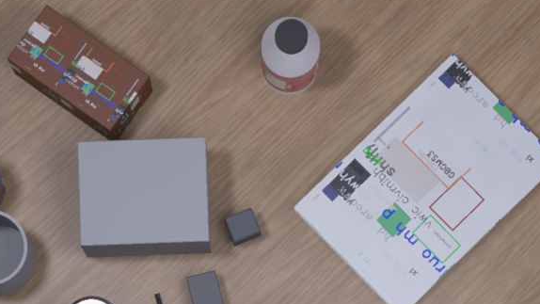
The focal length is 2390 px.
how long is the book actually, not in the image 0.7 ft
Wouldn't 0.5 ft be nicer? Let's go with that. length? 0.7 ft
